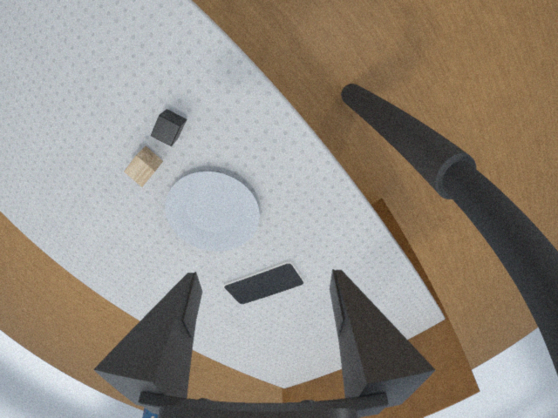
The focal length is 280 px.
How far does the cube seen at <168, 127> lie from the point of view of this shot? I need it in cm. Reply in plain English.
Close to 33.8 cm.
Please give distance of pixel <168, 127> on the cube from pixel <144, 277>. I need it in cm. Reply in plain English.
Straight line: 35.7 cm.
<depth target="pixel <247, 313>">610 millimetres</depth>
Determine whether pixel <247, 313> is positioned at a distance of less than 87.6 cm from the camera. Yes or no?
yes
